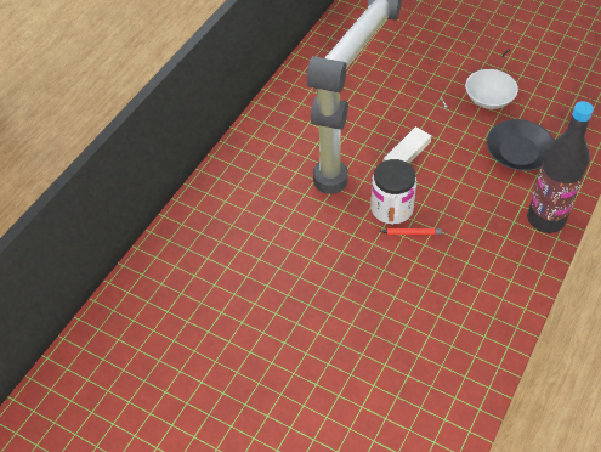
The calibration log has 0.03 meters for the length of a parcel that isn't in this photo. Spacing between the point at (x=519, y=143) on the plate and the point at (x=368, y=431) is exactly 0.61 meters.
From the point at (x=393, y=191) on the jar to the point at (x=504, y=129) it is 0.3 meters.
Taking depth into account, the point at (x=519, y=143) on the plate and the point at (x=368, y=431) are 0.61 meters apart.
